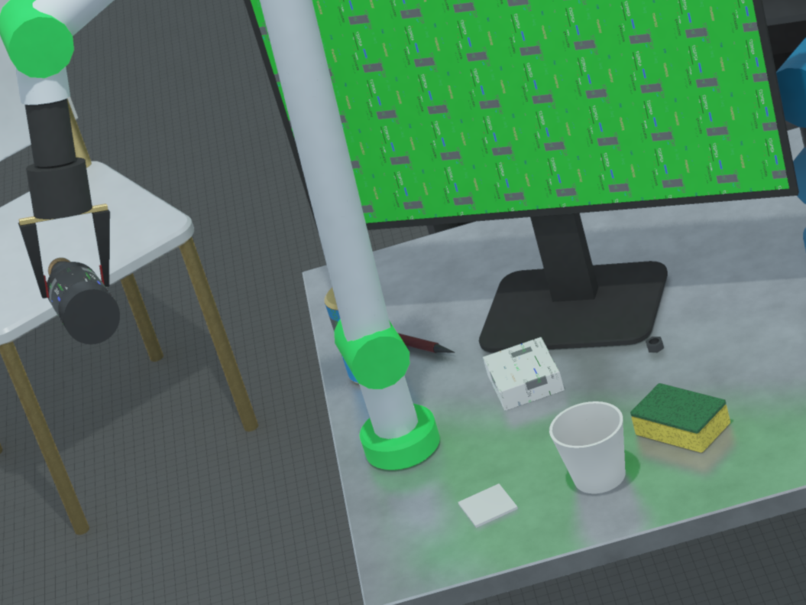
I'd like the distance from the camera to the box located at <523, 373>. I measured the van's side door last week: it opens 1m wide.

2.84m

